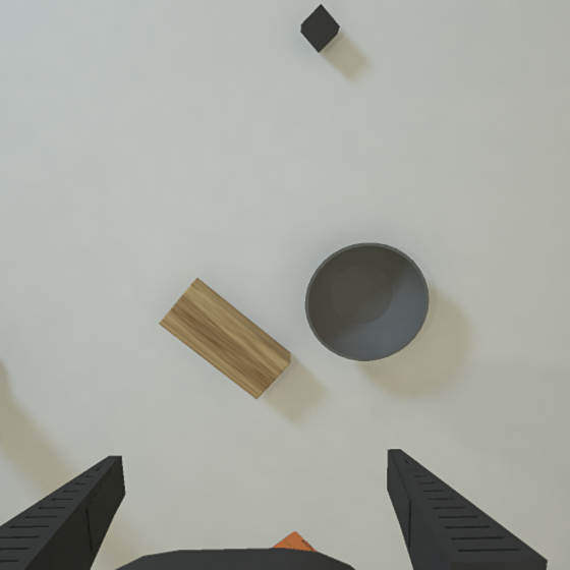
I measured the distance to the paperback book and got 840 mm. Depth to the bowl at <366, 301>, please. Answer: 452 mm
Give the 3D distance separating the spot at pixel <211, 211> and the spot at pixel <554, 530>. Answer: 535 mm
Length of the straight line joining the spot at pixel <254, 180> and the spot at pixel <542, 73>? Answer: 278 mm
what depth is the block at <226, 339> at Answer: 437 mm
